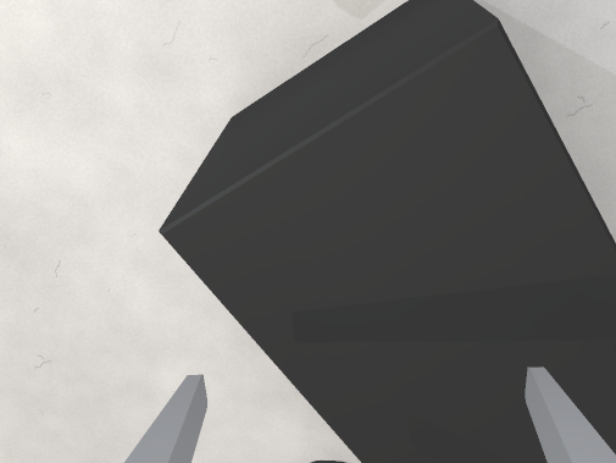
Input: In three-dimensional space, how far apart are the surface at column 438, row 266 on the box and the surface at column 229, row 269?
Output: 46 mm
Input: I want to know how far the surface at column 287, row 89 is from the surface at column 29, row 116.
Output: 94 mm
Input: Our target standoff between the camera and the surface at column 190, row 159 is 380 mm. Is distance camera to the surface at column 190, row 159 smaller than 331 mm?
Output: yes
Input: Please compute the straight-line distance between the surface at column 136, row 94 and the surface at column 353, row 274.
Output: 114 mm
